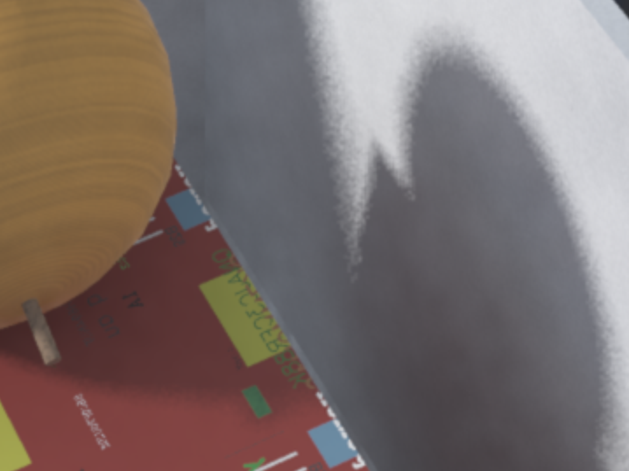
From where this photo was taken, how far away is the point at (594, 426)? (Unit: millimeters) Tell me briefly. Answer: Estimated at 445 mm.
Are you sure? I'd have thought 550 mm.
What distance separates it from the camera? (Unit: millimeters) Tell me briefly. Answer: Roughly 445 mm from the viewpoint.
